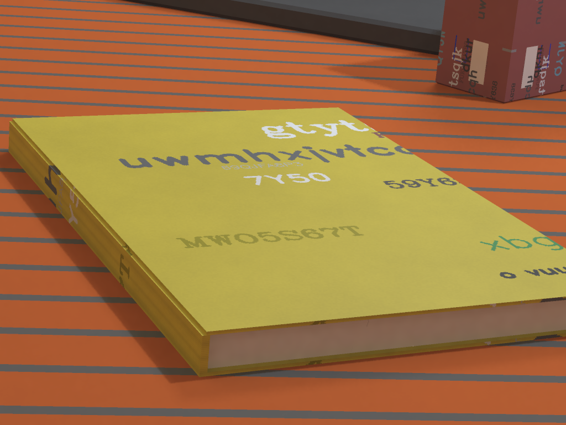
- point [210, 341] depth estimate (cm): 36
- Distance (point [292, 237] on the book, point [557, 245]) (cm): 8
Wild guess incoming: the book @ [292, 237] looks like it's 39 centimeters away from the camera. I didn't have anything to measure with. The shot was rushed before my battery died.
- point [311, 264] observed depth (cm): 41
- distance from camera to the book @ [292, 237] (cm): 43
